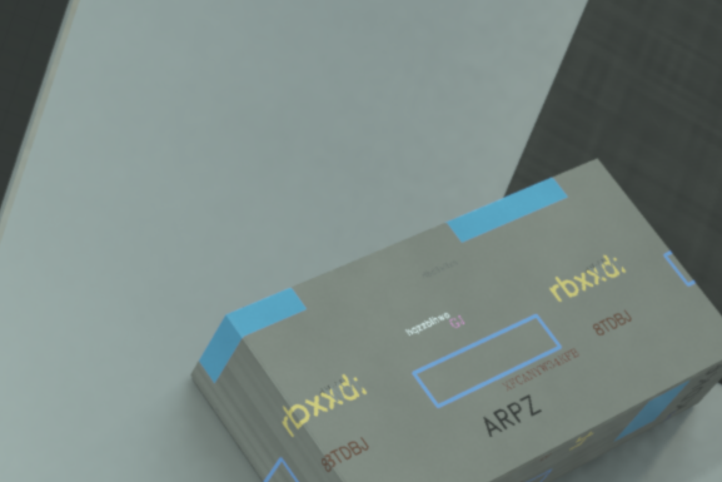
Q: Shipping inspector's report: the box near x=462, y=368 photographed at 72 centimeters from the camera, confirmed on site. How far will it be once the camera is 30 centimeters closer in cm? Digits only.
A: 42
